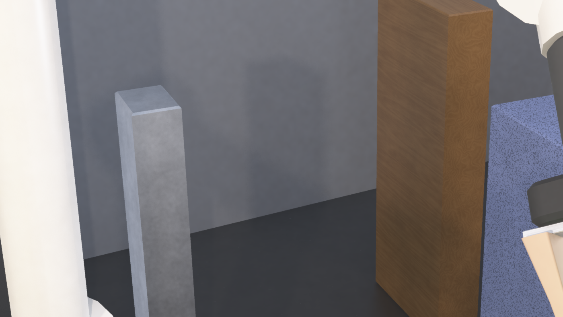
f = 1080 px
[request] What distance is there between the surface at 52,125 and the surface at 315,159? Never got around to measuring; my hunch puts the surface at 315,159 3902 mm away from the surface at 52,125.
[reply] 2903 mm.
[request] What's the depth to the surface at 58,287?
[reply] 922 mm.
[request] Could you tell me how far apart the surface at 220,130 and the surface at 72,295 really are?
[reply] 2620 mm.
